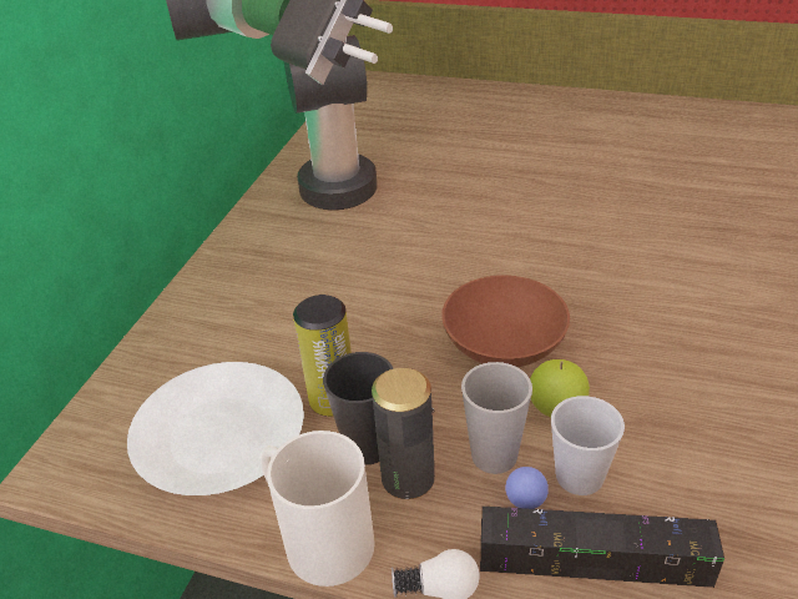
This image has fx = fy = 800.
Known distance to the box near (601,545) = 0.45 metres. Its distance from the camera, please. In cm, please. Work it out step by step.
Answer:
Distance from the camera = 45.0 cm (from the question)
Answer: 45.0 cm
